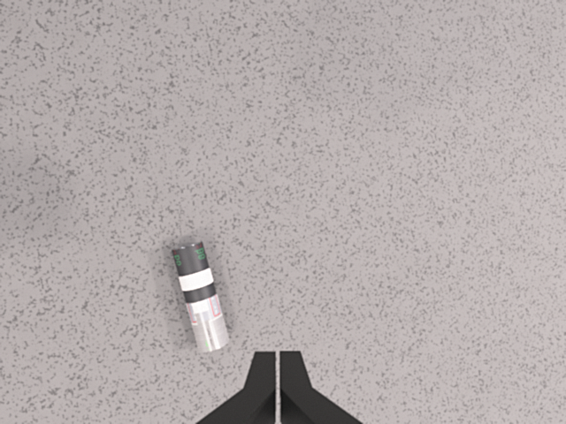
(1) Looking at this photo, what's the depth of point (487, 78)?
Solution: 34.6 centimetres
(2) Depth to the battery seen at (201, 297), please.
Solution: 26.3 centimetres
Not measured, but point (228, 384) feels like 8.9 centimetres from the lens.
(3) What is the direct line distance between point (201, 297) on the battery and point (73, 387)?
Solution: 10.1 centimetres
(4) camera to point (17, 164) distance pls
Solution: 25.8 centimetres
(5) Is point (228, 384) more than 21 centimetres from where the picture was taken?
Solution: Yes
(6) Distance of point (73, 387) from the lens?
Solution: 26.3 centimetres
